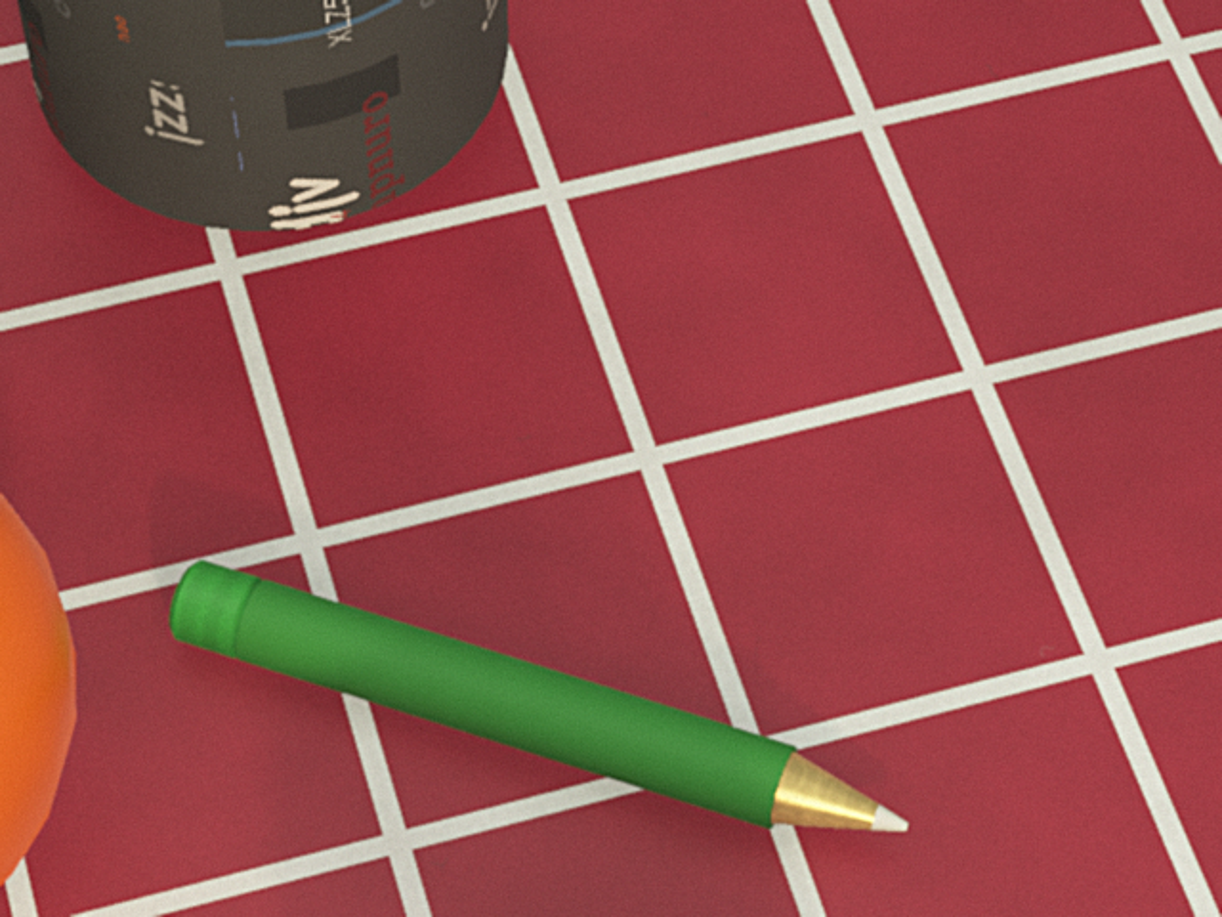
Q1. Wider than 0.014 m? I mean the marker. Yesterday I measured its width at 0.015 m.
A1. yes

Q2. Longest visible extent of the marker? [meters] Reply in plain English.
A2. 0.138 m end to end.

